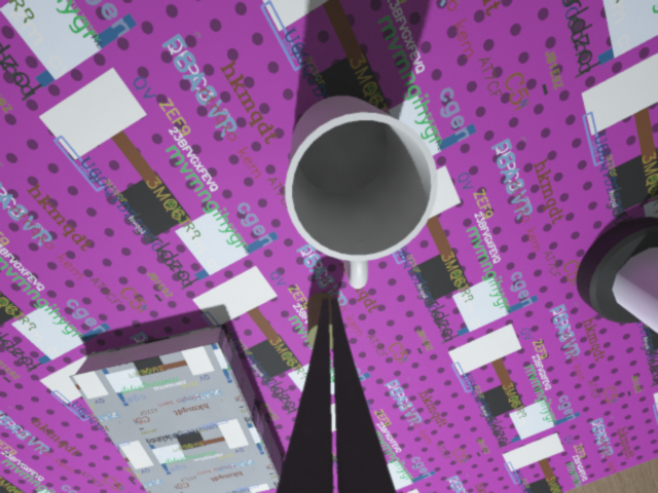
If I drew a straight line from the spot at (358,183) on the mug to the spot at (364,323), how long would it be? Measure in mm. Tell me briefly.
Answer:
Roughly 124mm.
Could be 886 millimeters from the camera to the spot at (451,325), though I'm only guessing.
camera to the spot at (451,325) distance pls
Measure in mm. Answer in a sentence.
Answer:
The depth is 342mm.
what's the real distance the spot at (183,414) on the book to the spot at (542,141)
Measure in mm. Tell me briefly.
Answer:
Somewhere around 355mm.
